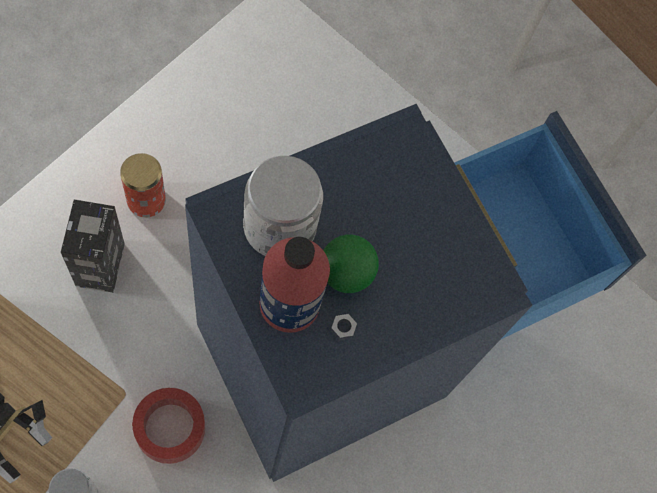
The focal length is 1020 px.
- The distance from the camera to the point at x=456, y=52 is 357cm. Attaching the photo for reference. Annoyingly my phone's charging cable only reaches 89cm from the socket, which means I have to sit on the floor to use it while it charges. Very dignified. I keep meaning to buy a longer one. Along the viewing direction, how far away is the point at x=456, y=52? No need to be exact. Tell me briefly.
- The point at x=456, y=52 sits 357cm from the camera.
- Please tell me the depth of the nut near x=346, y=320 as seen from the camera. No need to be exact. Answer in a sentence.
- The nut near x=346, y=320 has a depth from the camera of 144cm.
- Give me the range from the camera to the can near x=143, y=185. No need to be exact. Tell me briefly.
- The can near x=143, y=185 is at a depth of 201cm.
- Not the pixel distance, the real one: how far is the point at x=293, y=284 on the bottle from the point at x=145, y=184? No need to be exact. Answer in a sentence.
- Measured in 3D, the distance from the point at x=293, y=284 on the bottle to the point at x=145, y=184 is 81cm.
